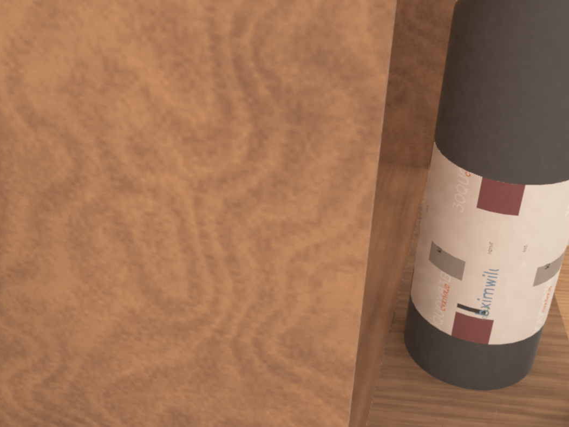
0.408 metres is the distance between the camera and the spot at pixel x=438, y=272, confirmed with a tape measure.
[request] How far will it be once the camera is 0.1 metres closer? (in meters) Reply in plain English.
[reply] Going by the figure you gave, it's 0.308 metres.
